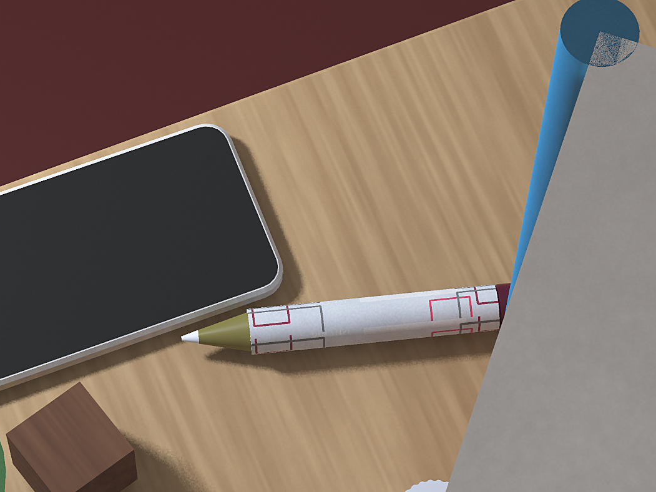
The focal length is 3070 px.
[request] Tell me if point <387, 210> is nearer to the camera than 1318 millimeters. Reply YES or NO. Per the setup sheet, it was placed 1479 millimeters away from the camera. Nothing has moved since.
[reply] NO
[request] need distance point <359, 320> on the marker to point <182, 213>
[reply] 103 millimeters
